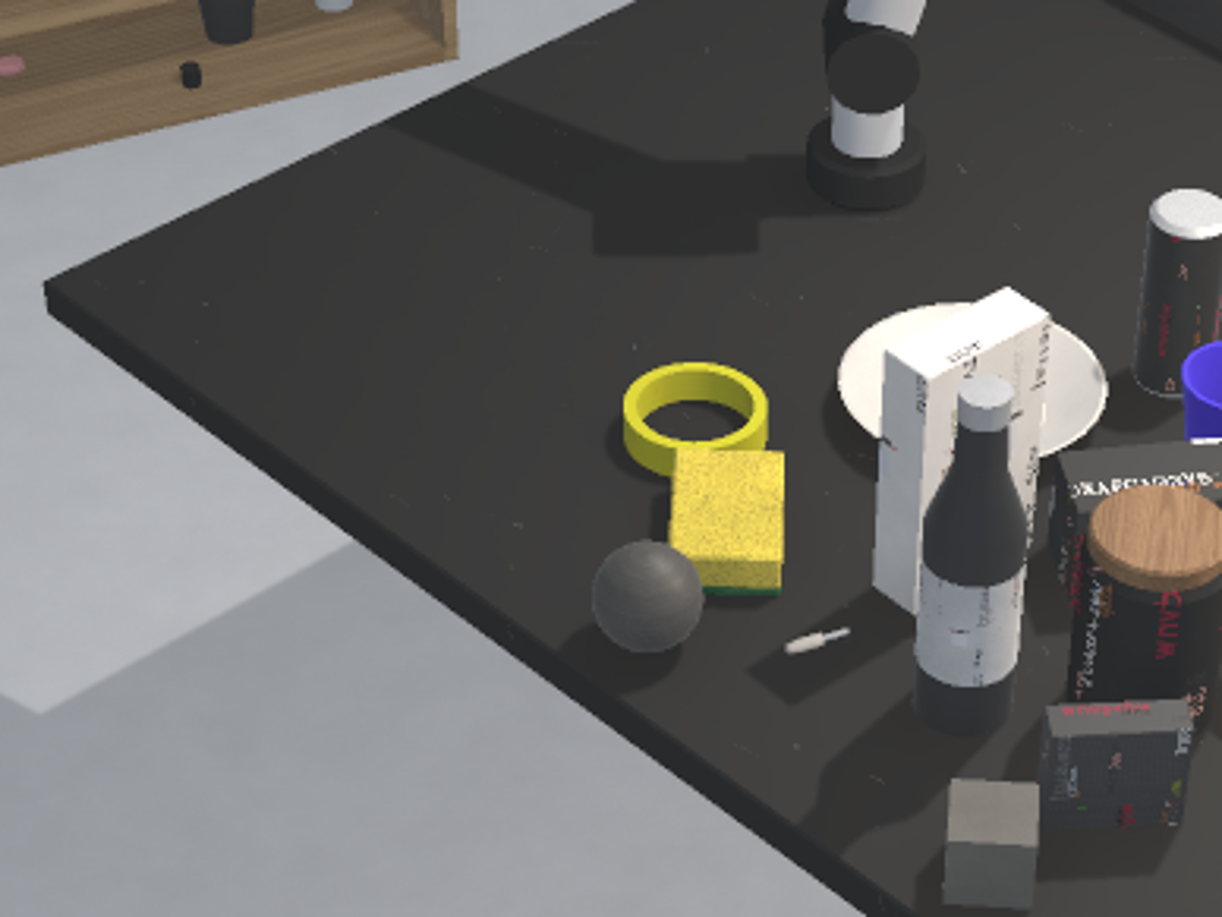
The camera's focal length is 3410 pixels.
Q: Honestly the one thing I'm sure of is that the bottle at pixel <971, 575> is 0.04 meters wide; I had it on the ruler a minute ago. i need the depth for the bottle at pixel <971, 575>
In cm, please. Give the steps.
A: Real size ≈ 4.0 cm (your figure)
Opposite edges: (921, 552), (1024, 560)
Apparent size = √((1024 − 921)² + (560 − 552)²) = 103 px
Depth = focal length × real size ÷ apparent size = 3410 × 4.0 ÷ 103 = 132.4 cm
